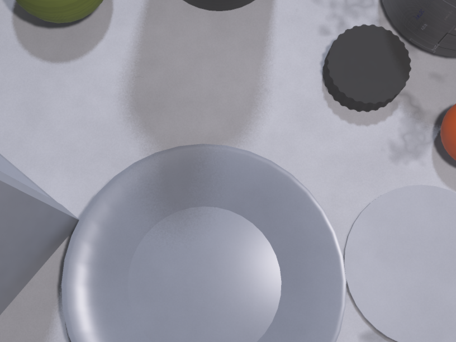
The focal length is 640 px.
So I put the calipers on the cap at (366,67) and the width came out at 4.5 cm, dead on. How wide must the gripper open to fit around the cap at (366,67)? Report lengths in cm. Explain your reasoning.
Actual span = 4.5 cm (given)
So the width is 4.5 cm.
